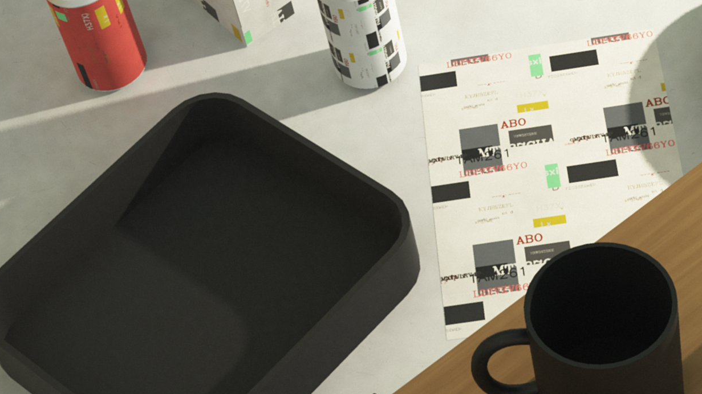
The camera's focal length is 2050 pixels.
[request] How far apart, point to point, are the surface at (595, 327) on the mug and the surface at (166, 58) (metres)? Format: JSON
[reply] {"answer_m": 0.72}
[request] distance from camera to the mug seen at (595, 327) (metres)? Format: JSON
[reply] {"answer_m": 1.27}
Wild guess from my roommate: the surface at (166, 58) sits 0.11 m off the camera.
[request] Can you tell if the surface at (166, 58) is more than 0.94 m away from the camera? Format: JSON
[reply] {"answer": true}
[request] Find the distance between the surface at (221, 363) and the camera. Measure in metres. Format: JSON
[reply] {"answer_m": 1.66}
